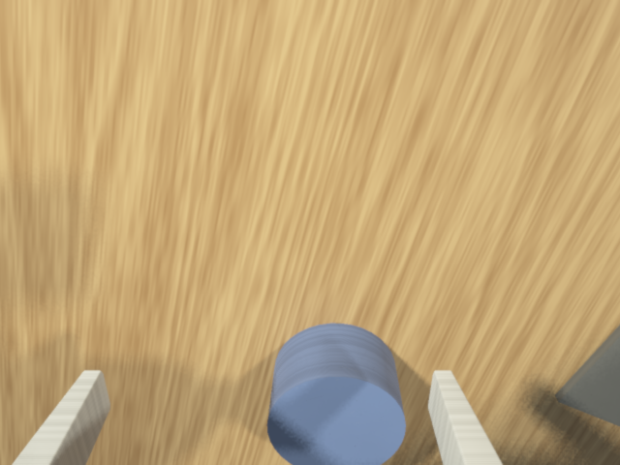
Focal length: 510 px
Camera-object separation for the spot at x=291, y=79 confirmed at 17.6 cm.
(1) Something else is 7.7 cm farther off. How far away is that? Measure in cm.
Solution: 25.3 cm.
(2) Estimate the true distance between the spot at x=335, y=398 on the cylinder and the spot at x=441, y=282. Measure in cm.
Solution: Approximately 6.4 cm.
